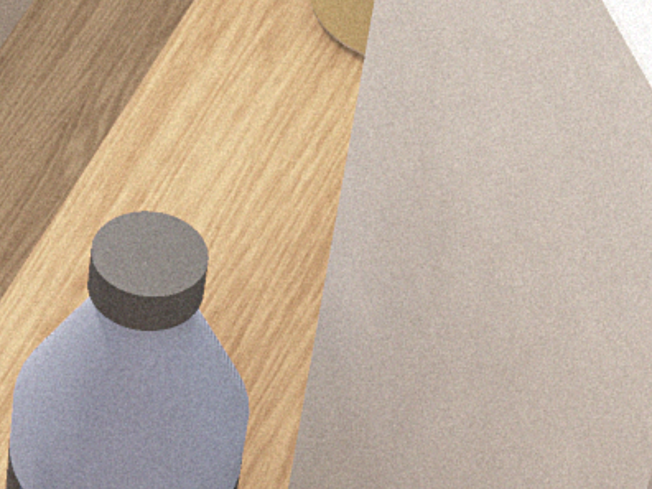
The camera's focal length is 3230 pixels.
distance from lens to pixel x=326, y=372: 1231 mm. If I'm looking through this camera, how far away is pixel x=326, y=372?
1231 mm
